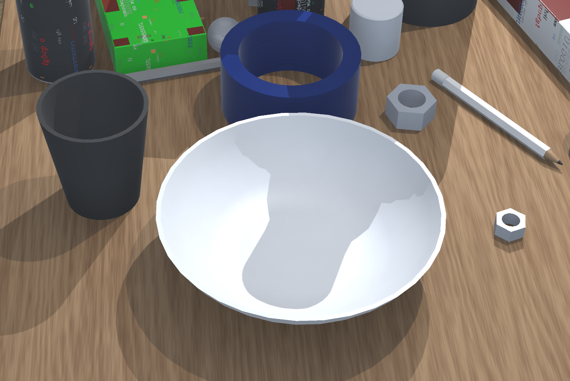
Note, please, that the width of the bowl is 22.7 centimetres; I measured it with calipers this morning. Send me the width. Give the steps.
Actual span = 22.7 cm (your figure)
So the width is 22.7 cm.
